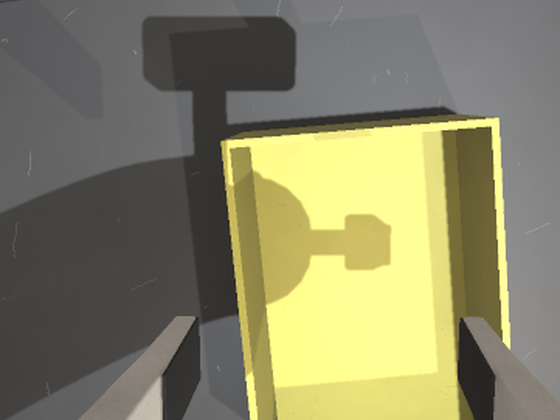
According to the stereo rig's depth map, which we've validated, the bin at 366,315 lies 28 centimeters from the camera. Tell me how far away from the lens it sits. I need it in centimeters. 28 centimetres
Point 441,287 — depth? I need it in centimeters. about 27.4 centimetres
